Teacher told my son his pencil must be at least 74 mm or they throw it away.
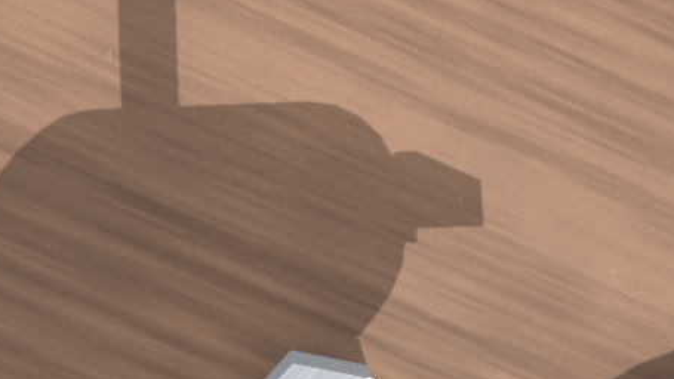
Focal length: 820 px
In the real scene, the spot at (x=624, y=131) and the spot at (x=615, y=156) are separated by 8 mm, point to point.
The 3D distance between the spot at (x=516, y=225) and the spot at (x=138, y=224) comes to 110 mm.
